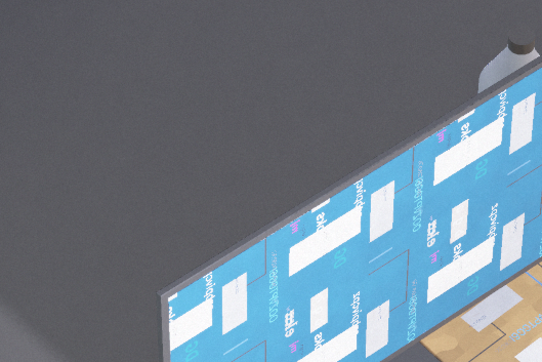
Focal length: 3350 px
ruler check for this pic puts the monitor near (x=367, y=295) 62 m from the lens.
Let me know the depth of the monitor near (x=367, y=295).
About 3.57 m, going by the photo. Is 62 m a typo?
